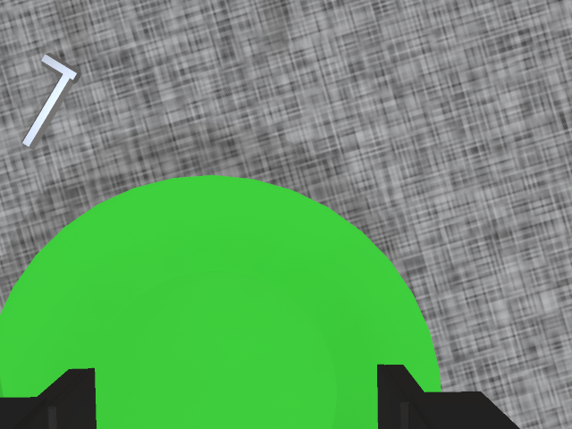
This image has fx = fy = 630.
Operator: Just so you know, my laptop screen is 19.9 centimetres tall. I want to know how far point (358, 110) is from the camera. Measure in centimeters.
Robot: 27.7
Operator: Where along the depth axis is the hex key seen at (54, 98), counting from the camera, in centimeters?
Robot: 26.9
